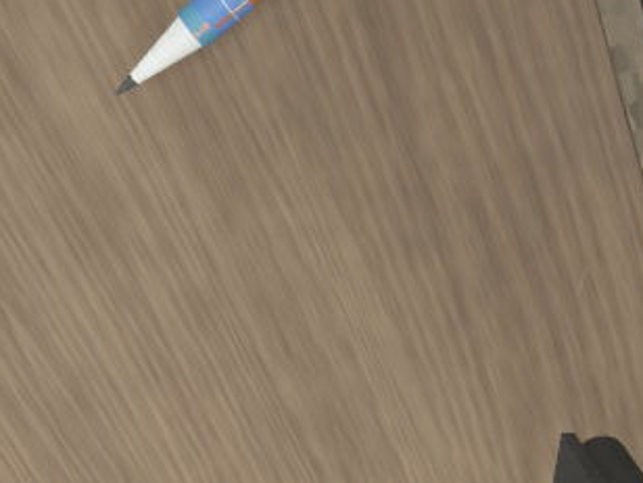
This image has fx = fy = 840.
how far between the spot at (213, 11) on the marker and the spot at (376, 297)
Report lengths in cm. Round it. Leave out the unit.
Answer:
16
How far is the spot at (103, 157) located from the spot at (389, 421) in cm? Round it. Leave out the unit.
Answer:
20
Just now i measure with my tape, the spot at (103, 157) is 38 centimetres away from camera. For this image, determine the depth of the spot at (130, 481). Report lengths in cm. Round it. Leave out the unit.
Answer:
44
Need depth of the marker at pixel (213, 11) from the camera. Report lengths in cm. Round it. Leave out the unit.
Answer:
34
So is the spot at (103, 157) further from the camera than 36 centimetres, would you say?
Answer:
Yes.
